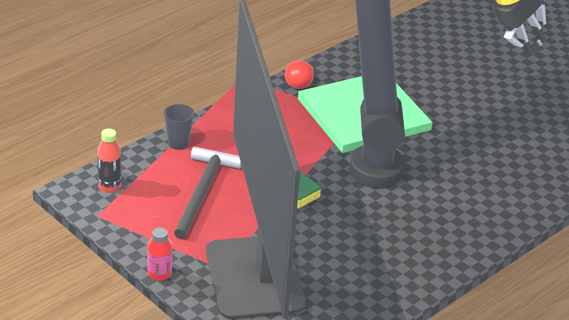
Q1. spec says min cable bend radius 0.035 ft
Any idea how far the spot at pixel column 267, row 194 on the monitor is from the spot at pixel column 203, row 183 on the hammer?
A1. 1.5 ft

